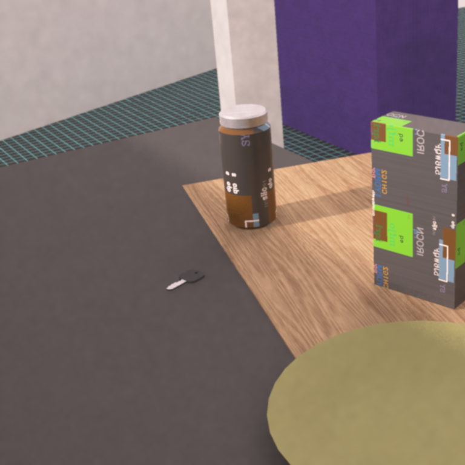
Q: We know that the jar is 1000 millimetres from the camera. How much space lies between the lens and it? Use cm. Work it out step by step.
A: Depth: about 100.0 cm (your figure)
So the depth is 100.0 cm.
